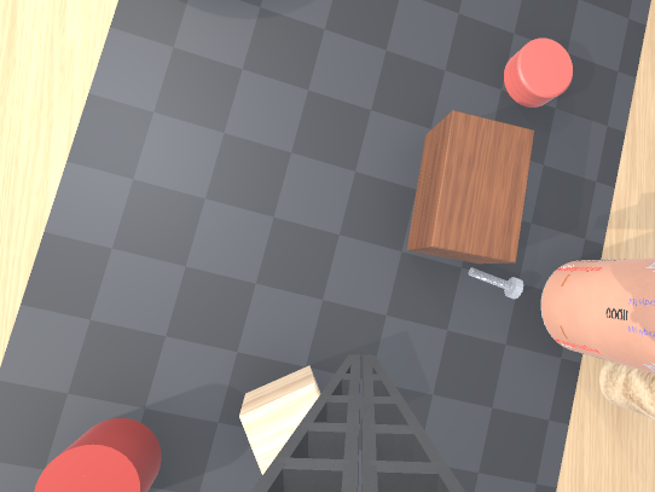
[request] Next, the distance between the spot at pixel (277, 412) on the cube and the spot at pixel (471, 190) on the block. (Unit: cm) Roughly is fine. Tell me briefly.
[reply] It's about 17 centimetres.
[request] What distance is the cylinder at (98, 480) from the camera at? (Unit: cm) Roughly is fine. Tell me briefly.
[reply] Somewhere near 22 centimetres.
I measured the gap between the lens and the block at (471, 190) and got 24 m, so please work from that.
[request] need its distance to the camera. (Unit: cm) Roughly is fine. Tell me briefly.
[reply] It looks closer to 24 centimetres, so I'd double-check that 24 m.
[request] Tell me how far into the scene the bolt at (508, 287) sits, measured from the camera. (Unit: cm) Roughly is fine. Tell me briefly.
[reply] Around 28 centimetres.
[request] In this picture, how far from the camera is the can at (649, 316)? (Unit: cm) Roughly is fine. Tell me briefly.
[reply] About 20 centimetres from the camera.
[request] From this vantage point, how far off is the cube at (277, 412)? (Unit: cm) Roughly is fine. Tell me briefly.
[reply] It's about 23 centimetres away.
